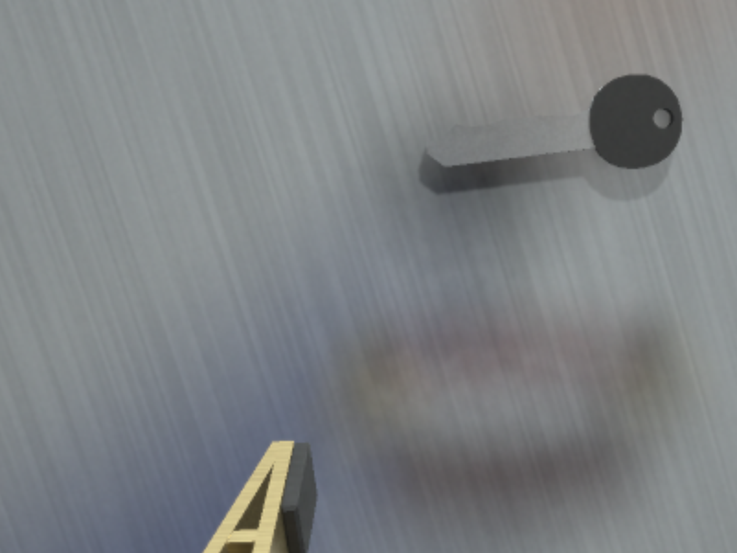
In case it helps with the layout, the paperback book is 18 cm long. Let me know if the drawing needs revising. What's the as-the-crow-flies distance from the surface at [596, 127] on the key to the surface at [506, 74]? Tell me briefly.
Just about 2.1 cm.
